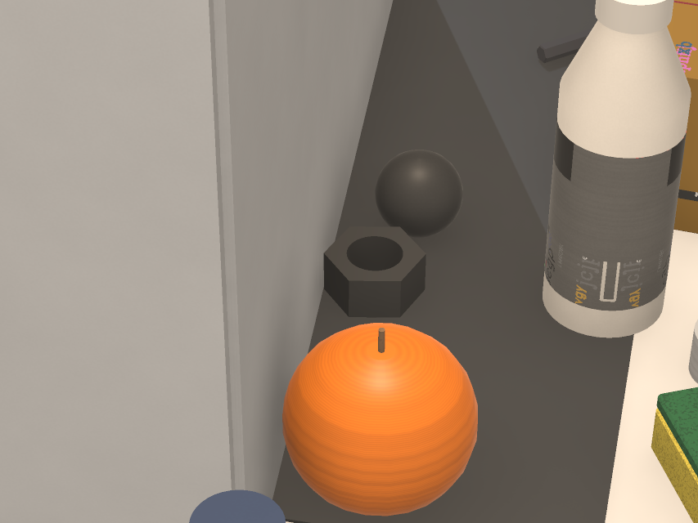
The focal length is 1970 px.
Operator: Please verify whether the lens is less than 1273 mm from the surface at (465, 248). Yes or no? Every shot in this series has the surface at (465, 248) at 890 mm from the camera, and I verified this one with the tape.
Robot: Yes.
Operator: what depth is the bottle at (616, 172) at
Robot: 788 mm.
